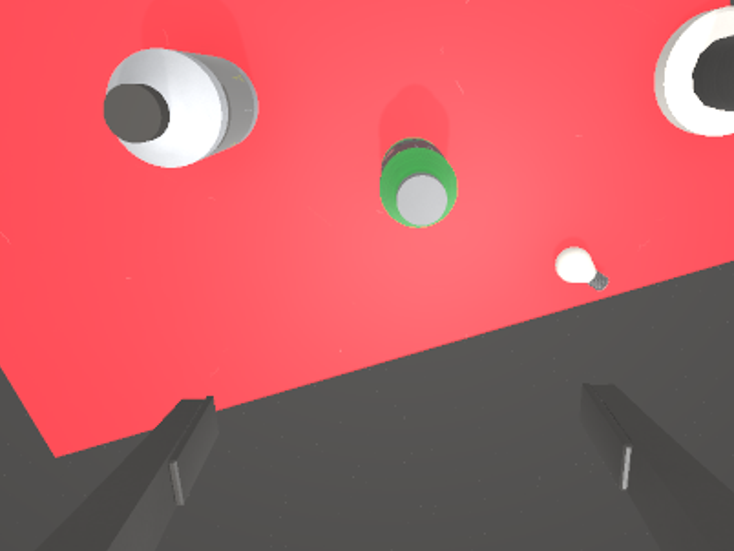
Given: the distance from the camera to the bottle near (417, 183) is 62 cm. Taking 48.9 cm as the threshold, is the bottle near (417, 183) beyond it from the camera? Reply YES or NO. YES
